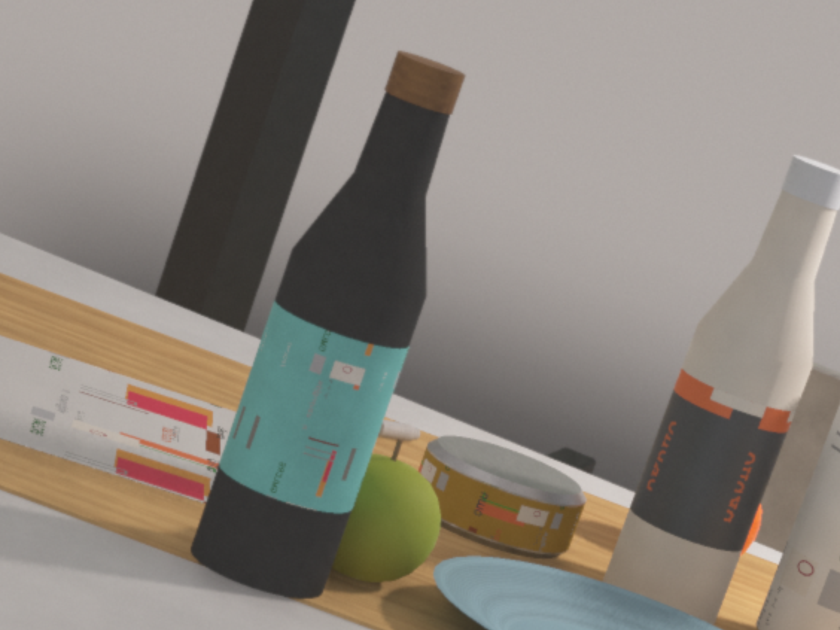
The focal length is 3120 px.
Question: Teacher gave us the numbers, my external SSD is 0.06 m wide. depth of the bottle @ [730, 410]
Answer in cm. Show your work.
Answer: True size ≈ 22.6 cm
Opposite edges: (659, 601), (822, 164)
Size in pixels = sqrt((822 - 659)^2 + (601 - 164)^2) = 466 px
Depth = focal length * true size / size in pixels = 3120 * 22.6 / 466 = 151.3 cm
